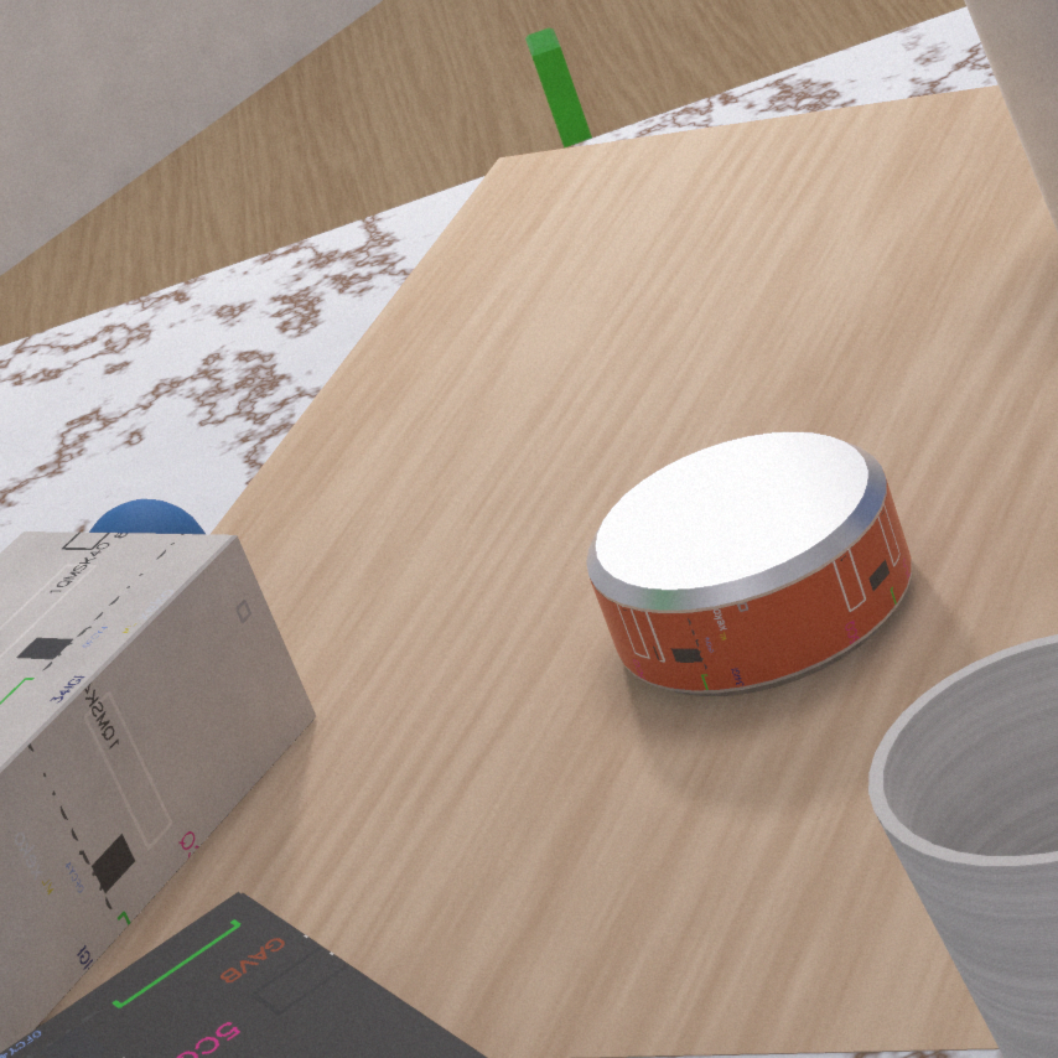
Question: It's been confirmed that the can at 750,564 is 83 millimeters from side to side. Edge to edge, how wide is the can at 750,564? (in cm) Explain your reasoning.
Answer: True size ≈ 8.3 cm (given)
No estimate is needed, so the answer is 8.3 cm.
